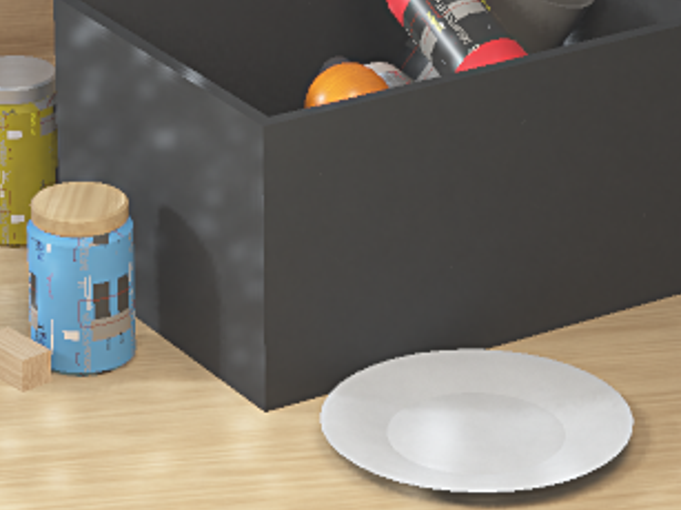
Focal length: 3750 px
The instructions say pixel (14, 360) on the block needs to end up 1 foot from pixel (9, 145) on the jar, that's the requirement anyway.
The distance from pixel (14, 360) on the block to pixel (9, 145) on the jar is 0.8 feet.
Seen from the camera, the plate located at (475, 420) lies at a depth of 8.7 feet.
